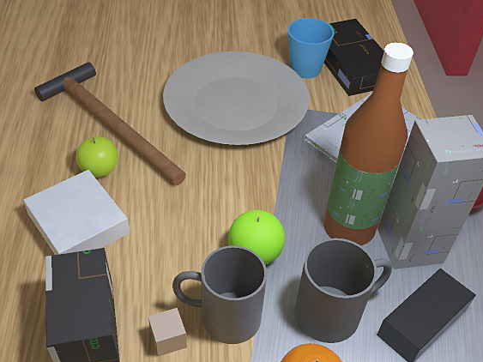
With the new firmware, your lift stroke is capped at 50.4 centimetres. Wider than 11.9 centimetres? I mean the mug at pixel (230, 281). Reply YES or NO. NO.
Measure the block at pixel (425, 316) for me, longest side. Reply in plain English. Approximately 12.3 centimetres.
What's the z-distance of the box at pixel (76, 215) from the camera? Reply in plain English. Depth: 83.5 centimetres.
